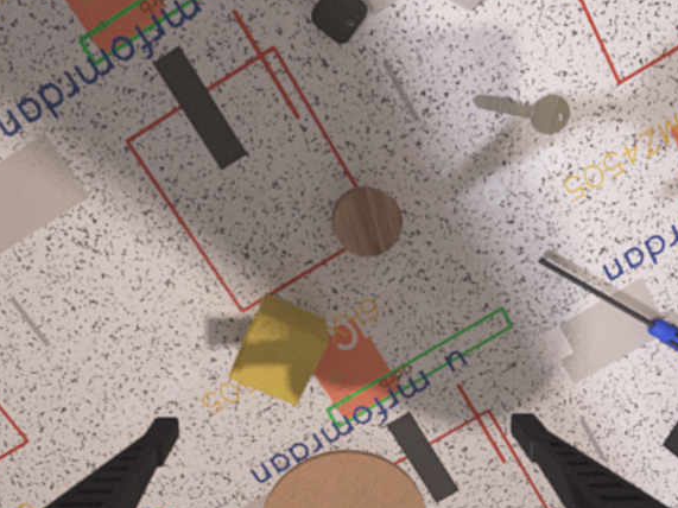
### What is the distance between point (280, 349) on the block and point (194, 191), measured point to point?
~0.093 m

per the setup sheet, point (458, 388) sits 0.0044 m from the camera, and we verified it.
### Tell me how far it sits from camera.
0.0044 m can't be right. It looks like about 0.277 m.

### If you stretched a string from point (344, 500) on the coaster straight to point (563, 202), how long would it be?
~0.208 m

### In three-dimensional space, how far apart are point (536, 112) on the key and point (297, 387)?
~0.183 m

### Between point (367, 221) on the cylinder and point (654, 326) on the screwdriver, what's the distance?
~0.173 m

